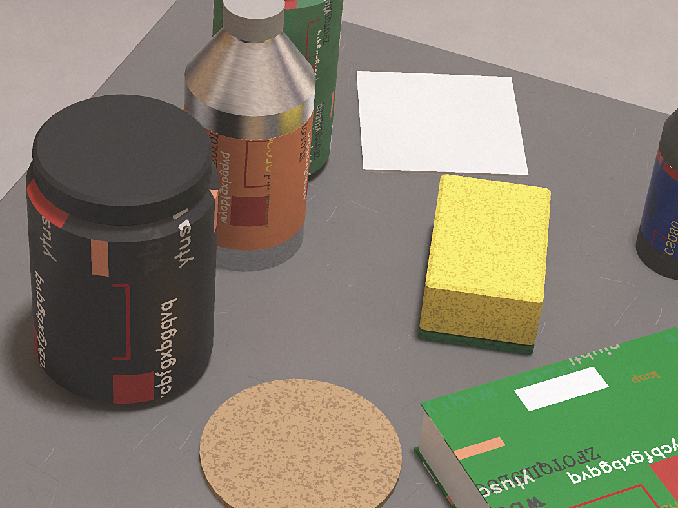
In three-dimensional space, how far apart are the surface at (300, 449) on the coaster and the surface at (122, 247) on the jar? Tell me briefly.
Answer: Looks like 134 millimetres.
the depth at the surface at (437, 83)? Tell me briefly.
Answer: Around 1100 millimetres.
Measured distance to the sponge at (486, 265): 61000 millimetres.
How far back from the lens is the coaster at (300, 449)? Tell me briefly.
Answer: 868 millimetres, roughly.
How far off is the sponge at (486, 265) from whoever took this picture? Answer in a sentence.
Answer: I think there's been a mix-up: it looks like 923 millimetres, not 61000 millimetres.
